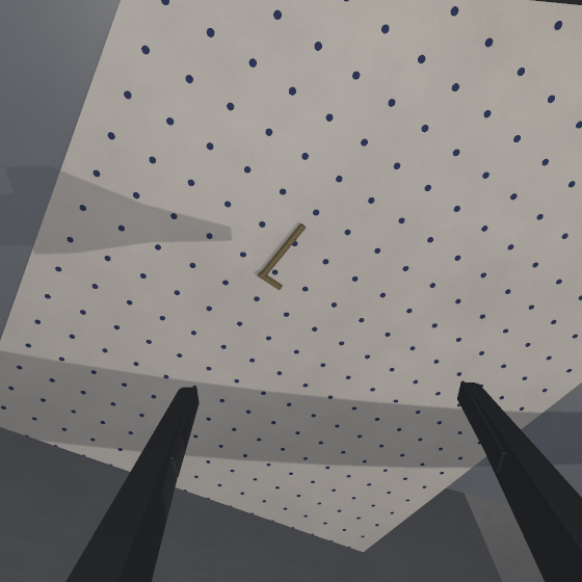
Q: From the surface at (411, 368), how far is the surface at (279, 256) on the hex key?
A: 12.3 centimetres
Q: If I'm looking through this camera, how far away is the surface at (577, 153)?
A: 20.2 centimetres
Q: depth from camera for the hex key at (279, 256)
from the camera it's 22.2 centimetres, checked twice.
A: 22.2 centimetres
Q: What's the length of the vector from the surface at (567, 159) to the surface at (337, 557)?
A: 42 centimetres
